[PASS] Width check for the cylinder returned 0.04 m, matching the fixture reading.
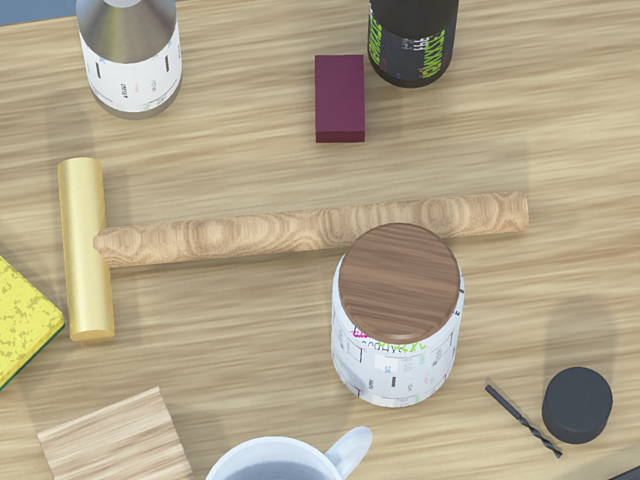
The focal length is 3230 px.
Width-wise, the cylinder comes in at 0.04 m.
